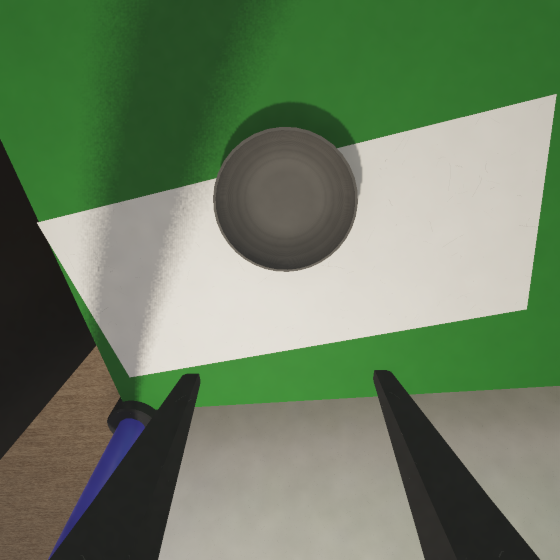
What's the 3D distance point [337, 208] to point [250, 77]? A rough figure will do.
Approx. 17 centimeters.
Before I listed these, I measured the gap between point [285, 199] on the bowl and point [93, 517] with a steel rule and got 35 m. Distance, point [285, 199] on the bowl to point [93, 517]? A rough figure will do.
I think there's been a mix-up: it looks like 35 centimeters, not 35 m.
